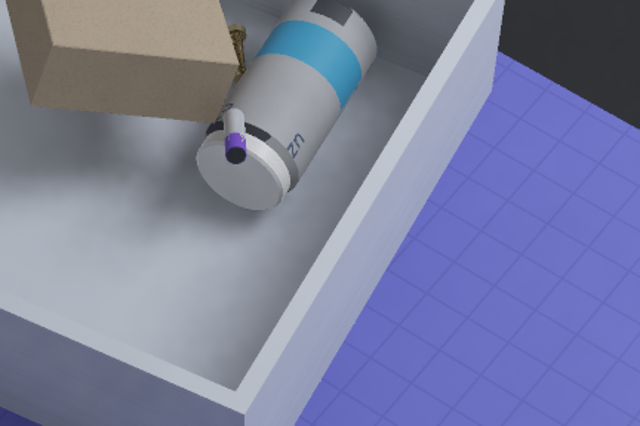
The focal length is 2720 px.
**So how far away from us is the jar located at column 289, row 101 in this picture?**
1.87 m, roughly.

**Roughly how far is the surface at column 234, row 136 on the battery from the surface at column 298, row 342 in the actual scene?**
Close to 0.17 m.

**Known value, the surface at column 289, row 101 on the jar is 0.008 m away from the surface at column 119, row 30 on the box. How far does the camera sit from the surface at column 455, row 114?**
1.9 m.

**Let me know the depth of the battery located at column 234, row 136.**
Maybe 1.82 m.

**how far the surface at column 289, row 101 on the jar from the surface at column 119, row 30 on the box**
I think there's been a mix-up: it looks like 0.13 m, not 0.008 m.

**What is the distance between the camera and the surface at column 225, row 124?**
That's 1.84 m.

